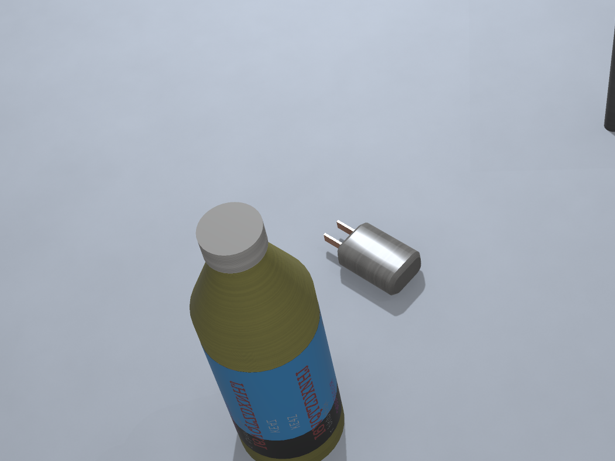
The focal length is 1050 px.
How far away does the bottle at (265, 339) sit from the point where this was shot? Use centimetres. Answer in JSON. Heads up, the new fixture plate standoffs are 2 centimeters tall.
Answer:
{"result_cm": 47.7}
